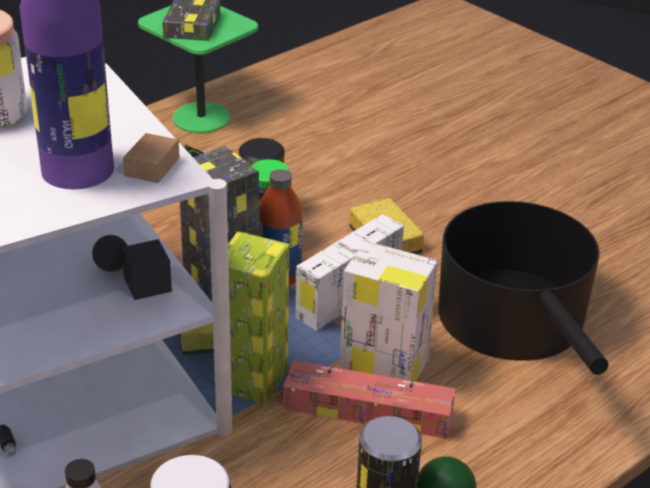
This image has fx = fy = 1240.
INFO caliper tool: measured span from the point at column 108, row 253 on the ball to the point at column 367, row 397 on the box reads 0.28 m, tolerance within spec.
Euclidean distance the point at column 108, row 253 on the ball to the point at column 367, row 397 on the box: 0.28 m
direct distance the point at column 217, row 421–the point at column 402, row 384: 0.18 m
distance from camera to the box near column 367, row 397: 1.18 m
